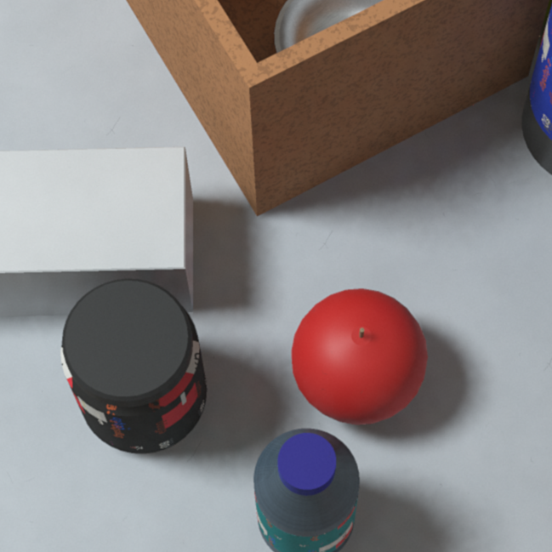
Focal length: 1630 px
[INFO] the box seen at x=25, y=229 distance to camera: 93.3 centimetres
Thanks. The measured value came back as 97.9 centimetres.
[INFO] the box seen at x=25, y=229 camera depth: 97.9 centimetres
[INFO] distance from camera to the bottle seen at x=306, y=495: 88.2 centimetres
